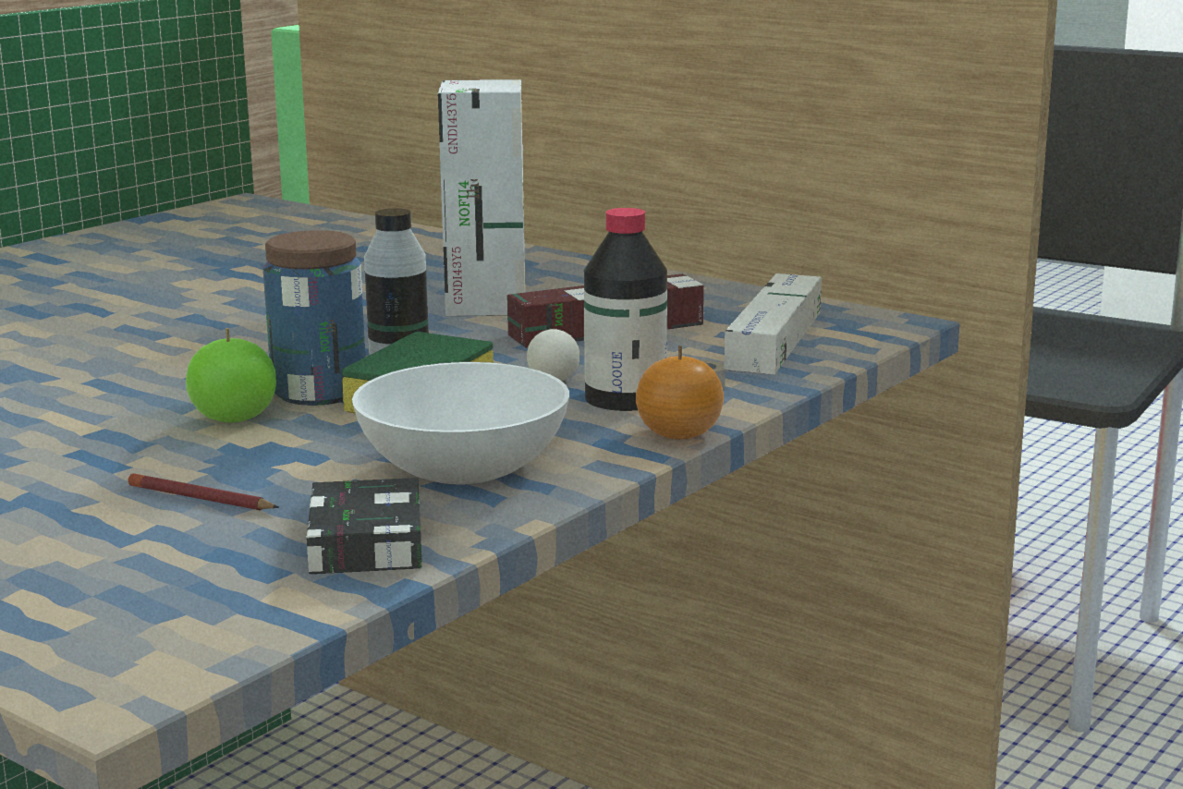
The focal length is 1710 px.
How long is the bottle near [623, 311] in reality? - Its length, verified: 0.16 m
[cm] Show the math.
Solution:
Physical size = 16.0 cm (your figure)
There's nothing to calculate: the length is 16.0 cm.
